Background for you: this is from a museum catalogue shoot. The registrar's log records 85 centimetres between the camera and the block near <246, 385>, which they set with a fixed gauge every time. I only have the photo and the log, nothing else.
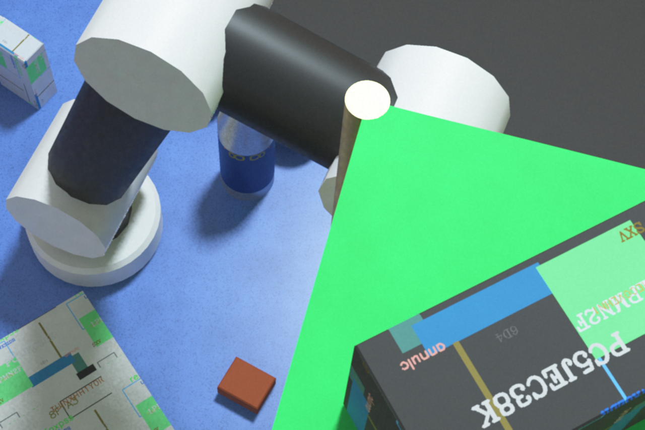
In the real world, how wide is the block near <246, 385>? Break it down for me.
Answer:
Distance from the camera = 85.0 cm (your figure)
Opposite edges: (225, 373), (267, 396)
Apparent size = sqrt((267 - 225)^2 + (396 - 373)^2) = 48 px
Focal length ≈ 1250 px
Actual size = distance from the camera * apparent size / focal length = 85.0 * 48 / 1250 = 3.3 cm
